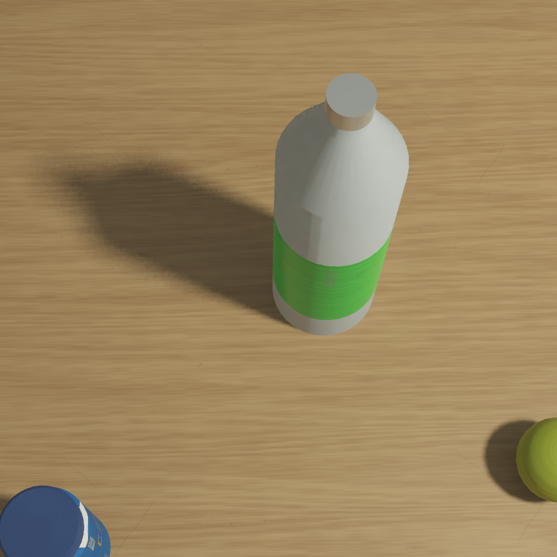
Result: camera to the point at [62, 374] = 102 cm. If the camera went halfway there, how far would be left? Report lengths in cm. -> 51
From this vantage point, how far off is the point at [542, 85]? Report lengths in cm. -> 115
